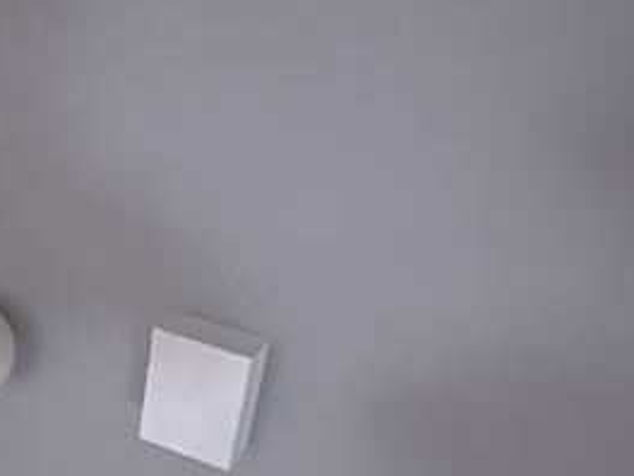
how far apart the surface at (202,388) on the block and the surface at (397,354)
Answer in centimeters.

6.5 cm.

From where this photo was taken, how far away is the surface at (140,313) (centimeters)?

22.5 cm.

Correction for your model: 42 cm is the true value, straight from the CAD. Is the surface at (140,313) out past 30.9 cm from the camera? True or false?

True.

